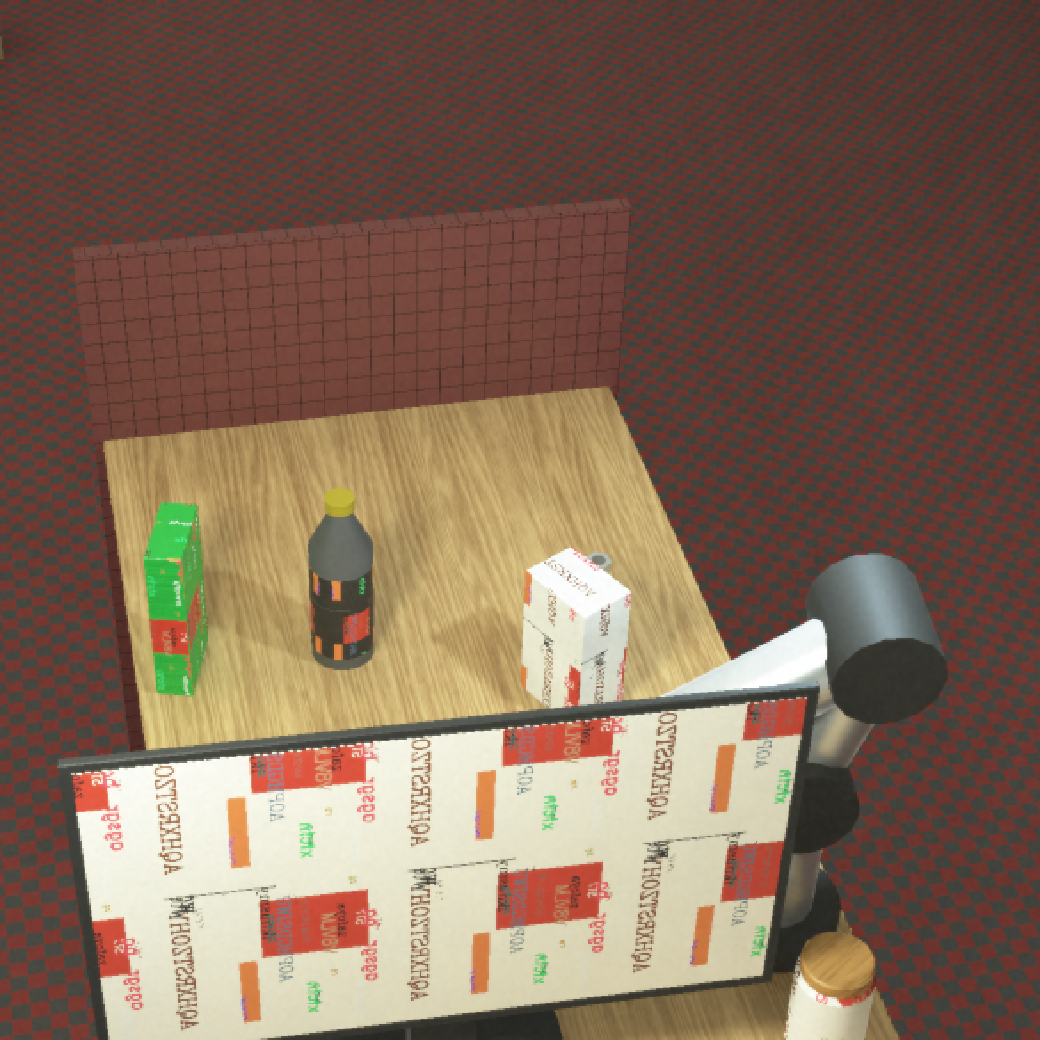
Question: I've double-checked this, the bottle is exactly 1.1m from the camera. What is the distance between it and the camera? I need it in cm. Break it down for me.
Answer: Distance from the camera ≈ 110.0 cm (your figure)
No estimate is needed, so the answer is 110.0 cm.
